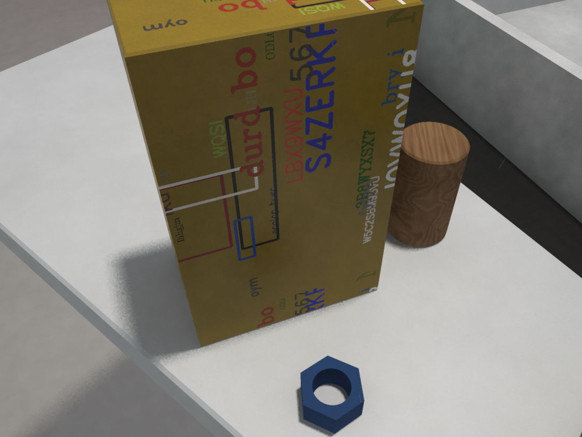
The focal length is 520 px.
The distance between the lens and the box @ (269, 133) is 179 mm.
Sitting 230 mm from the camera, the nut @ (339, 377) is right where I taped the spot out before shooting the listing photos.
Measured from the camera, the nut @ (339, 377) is 230 mm away.
